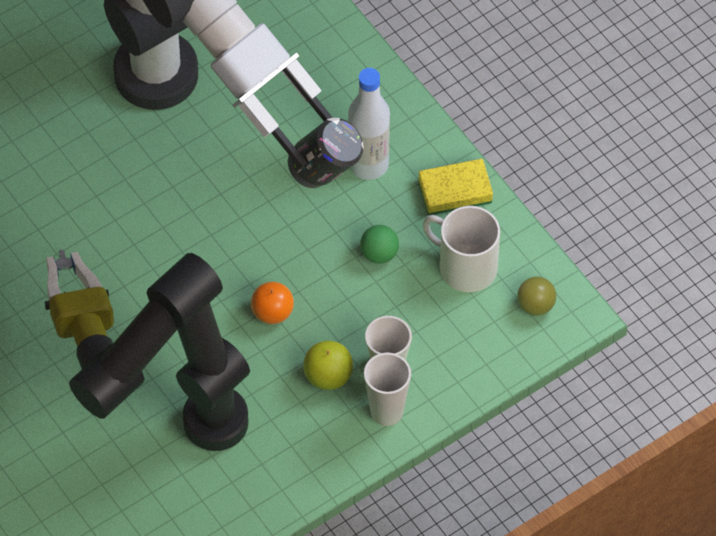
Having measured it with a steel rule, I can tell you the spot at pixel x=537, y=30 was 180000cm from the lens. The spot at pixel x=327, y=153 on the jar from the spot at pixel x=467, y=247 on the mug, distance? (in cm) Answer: 45cm
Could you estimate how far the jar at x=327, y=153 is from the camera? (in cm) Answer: 517cm
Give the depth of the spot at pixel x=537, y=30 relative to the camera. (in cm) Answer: That 180000cm doesn't fit this picture. I'd estimate 656cm.
